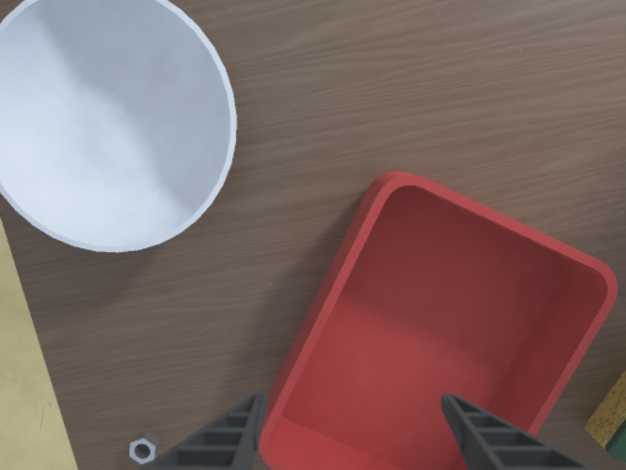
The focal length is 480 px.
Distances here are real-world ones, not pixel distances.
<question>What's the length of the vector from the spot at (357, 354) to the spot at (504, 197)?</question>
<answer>about 12.9 cm</answer>
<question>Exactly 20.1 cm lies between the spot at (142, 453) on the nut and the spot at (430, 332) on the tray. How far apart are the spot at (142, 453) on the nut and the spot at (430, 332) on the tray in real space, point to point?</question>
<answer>20.1 cm</answer>
